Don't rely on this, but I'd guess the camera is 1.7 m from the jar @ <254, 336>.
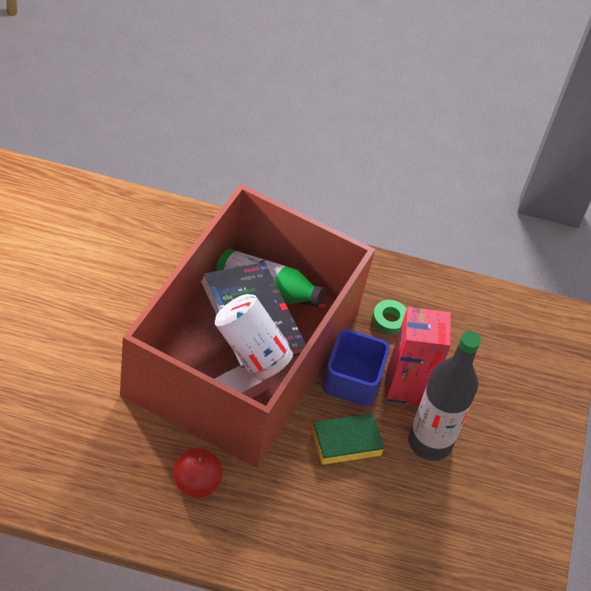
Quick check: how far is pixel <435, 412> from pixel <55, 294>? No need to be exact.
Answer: 0.7 m
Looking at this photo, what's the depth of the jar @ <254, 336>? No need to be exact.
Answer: 2.2 m
